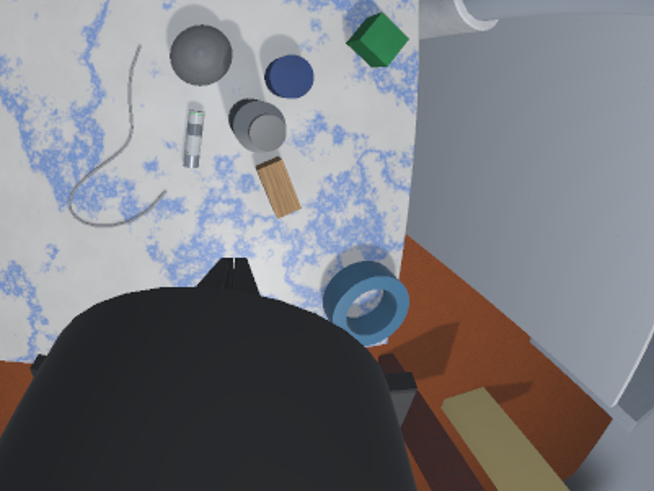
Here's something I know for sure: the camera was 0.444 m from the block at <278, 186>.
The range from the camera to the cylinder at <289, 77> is 0.383 m.
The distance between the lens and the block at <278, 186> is 0.444 m.
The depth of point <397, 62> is 0.451 m.
